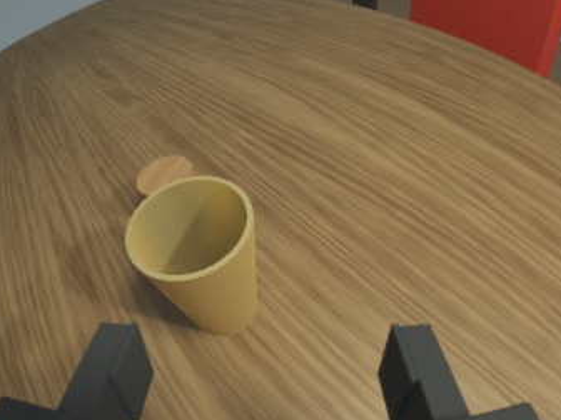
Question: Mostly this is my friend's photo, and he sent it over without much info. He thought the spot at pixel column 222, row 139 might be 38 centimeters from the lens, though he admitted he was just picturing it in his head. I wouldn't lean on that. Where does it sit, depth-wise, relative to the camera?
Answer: 36 centimeters

